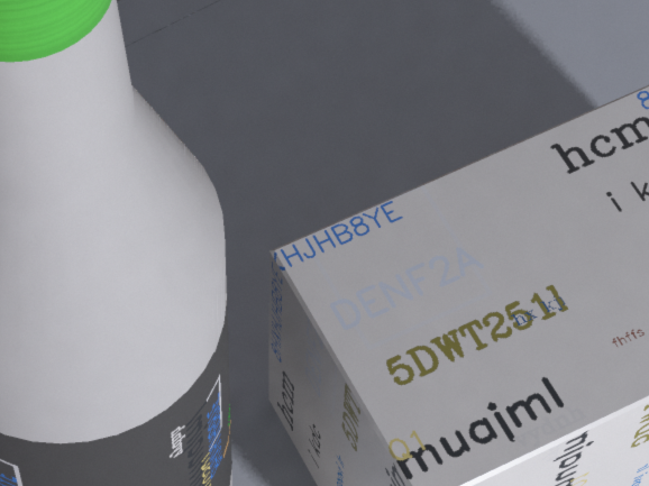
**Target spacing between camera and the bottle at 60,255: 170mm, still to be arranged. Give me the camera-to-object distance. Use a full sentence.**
Measured from the camera, the bottle at 60,255 is 348mm away.

